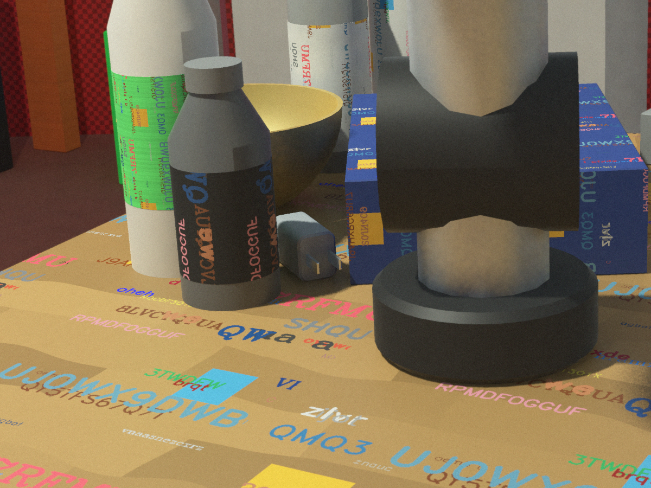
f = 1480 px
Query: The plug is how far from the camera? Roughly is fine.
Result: 80 cm.
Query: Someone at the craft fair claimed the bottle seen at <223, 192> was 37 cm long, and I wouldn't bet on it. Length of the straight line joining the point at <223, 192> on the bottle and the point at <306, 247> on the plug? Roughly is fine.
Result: 7 cm.
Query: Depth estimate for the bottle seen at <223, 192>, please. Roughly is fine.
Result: 75 cm.
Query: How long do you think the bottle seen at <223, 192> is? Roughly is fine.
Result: 13 cm.
